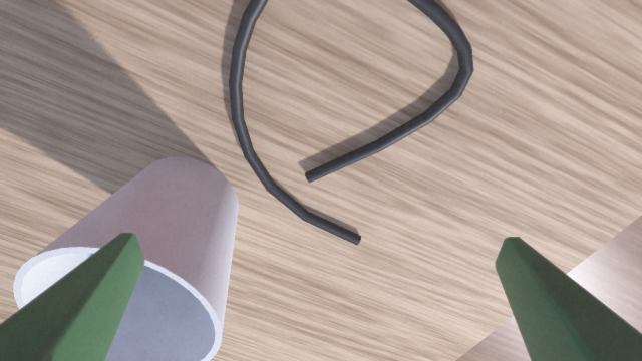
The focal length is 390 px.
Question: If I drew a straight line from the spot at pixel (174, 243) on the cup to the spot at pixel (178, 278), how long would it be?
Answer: approximately 1.6cm

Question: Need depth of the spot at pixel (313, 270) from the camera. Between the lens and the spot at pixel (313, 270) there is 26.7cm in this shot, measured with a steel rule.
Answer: 26.7cm

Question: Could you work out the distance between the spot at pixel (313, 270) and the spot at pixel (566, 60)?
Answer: approximately 18.8cm

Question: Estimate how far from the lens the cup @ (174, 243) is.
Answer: approximately 15.9cm

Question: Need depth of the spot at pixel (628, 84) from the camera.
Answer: approximately 18.3cm

